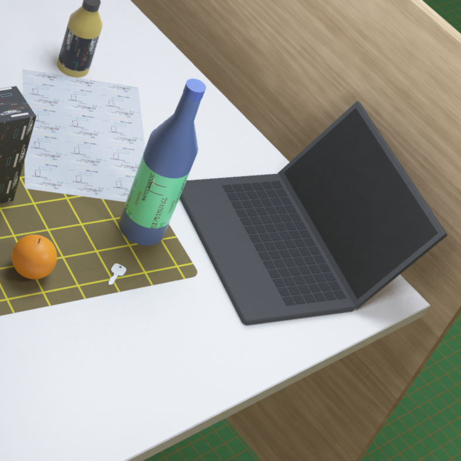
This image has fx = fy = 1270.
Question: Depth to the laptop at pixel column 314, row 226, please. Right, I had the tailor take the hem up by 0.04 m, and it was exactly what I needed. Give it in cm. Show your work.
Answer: Actual size ~ 34.3 cm
Edges: (216, 272), (408, 176)
Size in the image = sqrt((408 - 216)**2 + (272 - 176)**2) = 215 px
Distance from the camera = focal length * actual size / size in the image = 1270 * 34.3 / 215 = 202.6 cm
